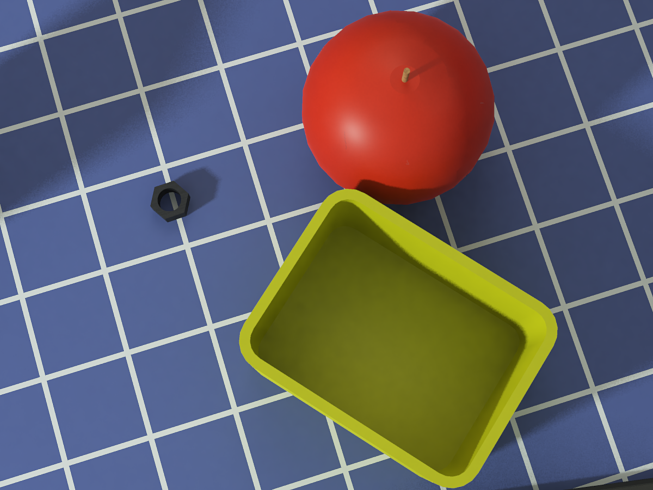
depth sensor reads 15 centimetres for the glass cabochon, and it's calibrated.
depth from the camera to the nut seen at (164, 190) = 48 centimetres
